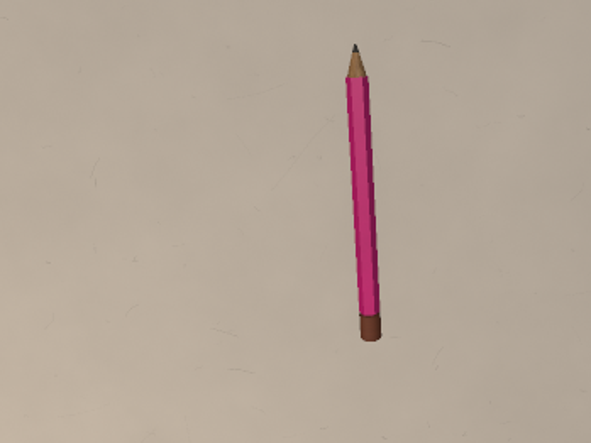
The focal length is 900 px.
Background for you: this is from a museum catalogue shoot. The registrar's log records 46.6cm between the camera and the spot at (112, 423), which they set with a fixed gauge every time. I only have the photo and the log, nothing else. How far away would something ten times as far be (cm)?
466cm
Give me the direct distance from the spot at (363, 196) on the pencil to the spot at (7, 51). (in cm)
16.9cm
